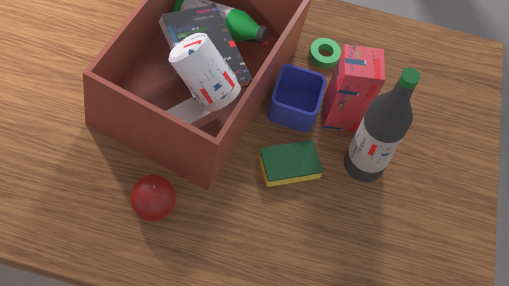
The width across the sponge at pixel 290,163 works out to 0.07 meters.
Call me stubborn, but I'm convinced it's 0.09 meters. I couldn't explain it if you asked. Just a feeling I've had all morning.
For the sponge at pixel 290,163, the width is 0.07 meters.
